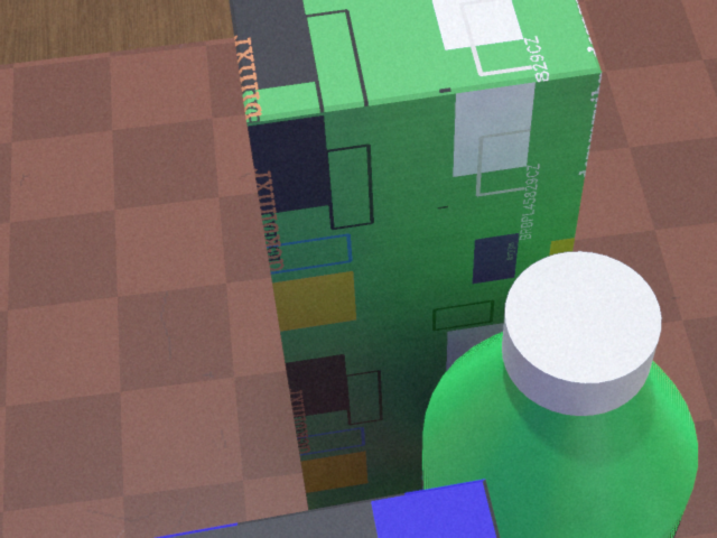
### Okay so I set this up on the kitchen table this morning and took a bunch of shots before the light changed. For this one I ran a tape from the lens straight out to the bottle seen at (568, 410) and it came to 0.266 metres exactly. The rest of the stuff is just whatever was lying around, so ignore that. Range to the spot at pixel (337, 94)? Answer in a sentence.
Measured from the camera, the spot at pixel (337, 94) is 0.273 metres away.

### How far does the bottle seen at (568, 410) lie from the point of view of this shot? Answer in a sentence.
The depth of the bottle seen at (568, 410) is 0.266 metres.

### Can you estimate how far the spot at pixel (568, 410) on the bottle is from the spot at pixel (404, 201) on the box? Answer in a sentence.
The vector from the spot at pixel (404, 201) on the box to the spot at pixel (568, 410) on the bottle has a length of 0.063 metres.

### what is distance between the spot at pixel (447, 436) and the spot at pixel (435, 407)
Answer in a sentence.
Between the spot at pixel (447, 436) and the spot at pixel (435, 407), the distance is 0.012 metres.

